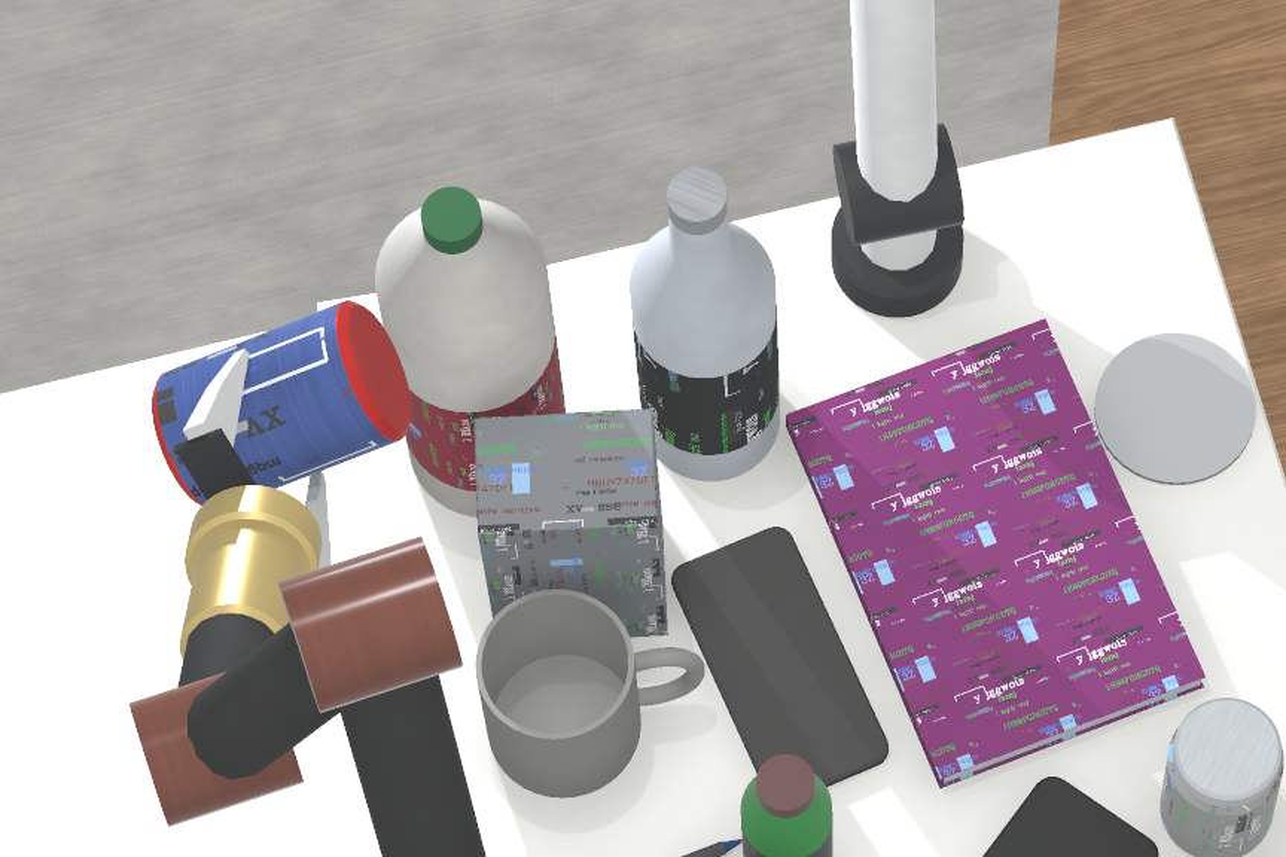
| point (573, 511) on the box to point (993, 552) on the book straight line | 1 ft. |
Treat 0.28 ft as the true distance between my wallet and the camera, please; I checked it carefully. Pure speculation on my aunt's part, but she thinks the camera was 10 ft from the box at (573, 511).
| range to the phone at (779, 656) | 10 ft. |
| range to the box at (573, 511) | 9 ft. |
